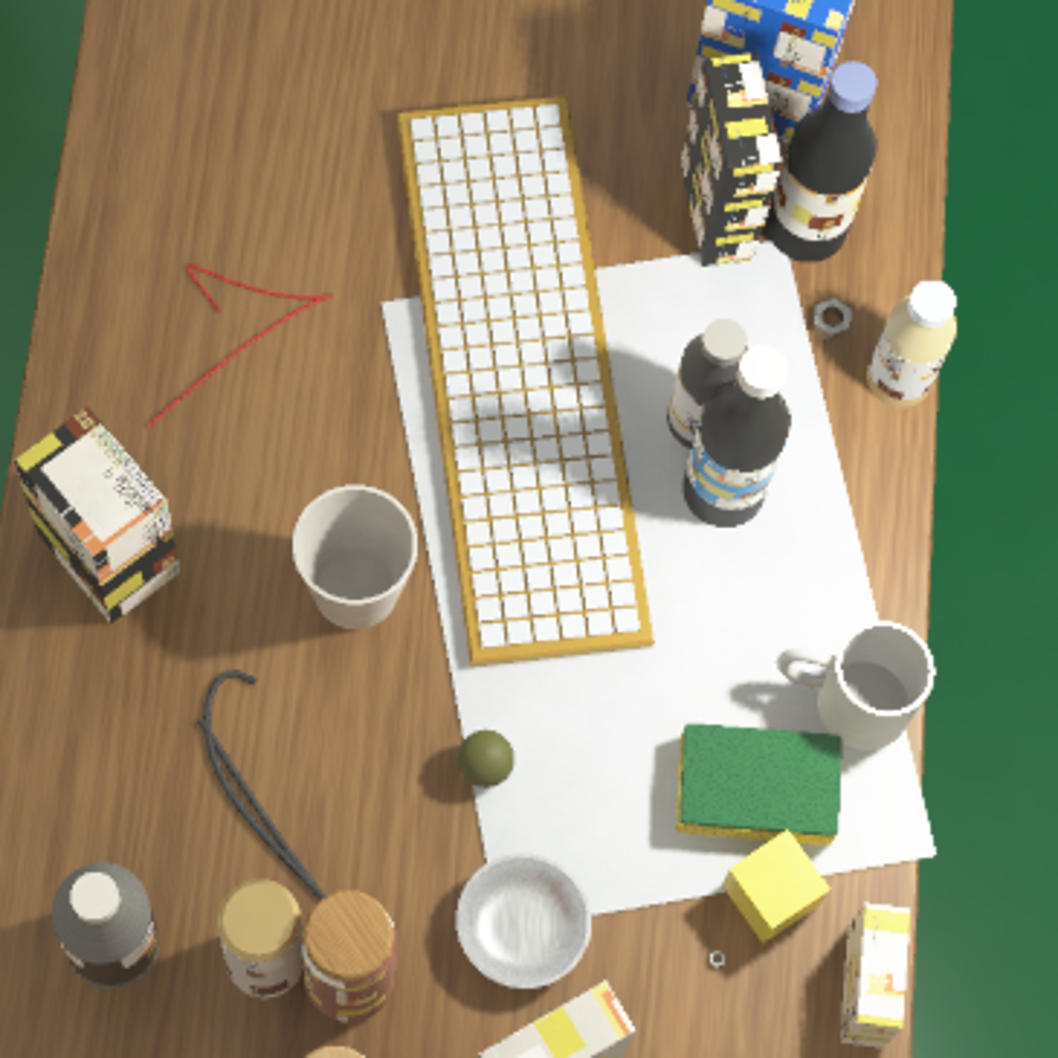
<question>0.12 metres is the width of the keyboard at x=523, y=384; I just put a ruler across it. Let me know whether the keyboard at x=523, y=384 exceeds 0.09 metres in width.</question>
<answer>Yes.</answer>
